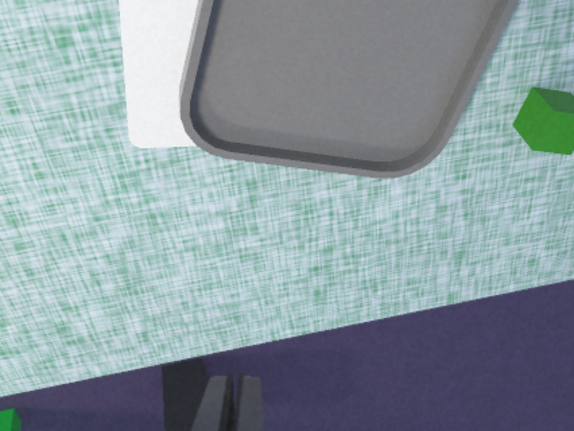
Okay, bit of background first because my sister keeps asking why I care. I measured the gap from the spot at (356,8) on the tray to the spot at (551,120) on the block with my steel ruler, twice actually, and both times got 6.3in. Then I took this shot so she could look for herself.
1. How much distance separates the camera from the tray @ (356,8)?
16.8in
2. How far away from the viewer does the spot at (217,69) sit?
17.2in
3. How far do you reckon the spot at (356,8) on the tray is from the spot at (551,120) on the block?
6.3in
